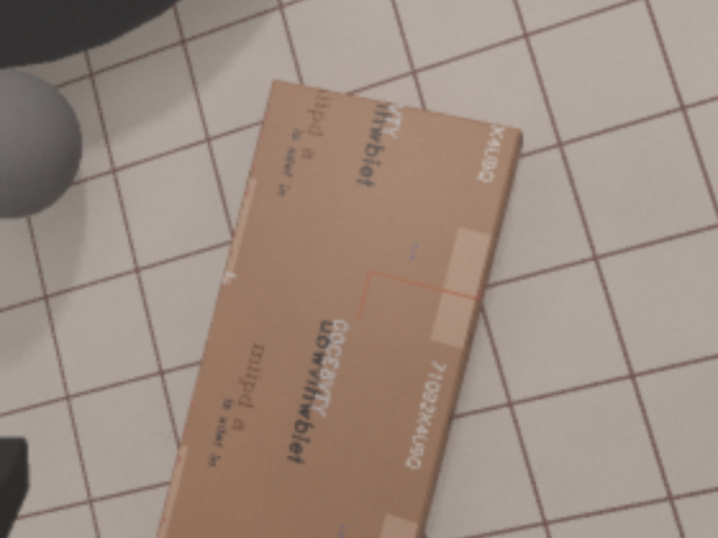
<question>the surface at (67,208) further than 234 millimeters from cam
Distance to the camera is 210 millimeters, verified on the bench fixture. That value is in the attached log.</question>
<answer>no</answer>
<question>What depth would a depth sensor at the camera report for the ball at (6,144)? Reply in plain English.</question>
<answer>181 millimeters from the camera.</answer>
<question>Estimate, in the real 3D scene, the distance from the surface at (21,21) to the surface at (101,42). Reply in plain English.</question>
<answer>It comes to 22 millimeters.</answer>
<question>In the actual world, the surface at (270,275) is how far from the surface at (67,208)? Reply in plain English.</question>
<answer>Straight line: 56 millimeters.</answer>
